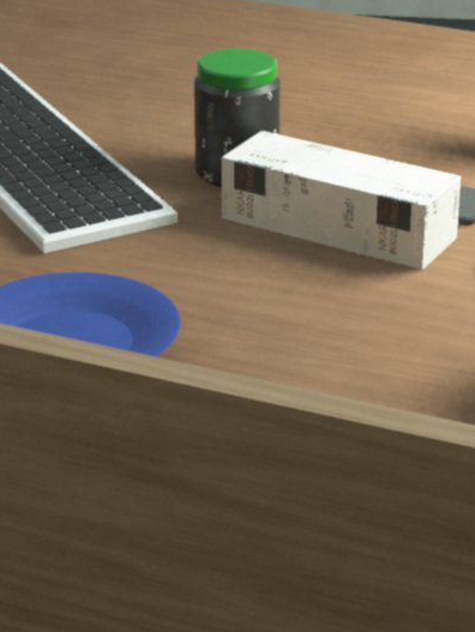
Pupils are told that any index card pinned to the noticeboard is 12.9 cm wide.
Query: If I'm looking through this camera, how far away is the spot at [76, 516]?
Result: 96.6 cm
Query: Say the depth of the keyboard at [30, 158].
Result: 163.8 cm
